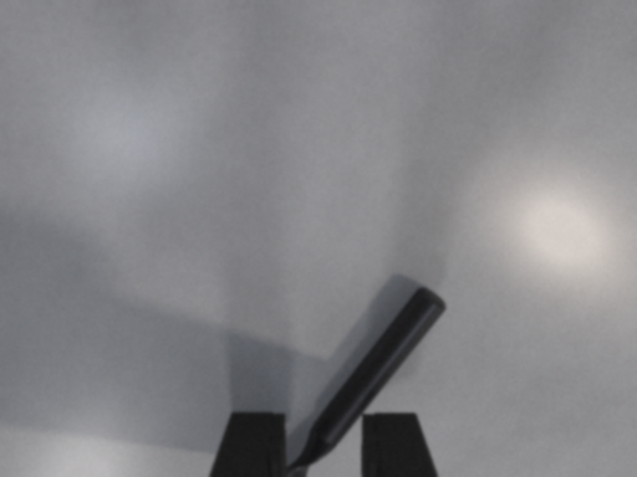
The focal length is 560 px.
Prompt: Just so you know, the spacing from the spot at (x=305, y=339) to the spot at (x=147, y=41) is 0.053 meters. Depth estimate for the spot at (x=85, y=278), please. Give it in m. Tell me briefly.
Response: 0.082 meters.

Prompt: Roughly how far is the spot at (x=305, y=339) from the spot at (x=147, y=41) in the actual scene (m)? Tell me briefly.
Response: 0.053 meters, going by the figure you gave.

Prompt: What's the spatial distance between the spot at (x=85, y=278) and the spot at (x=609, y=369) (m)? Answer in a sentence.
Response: It comes to 0.105 meters.

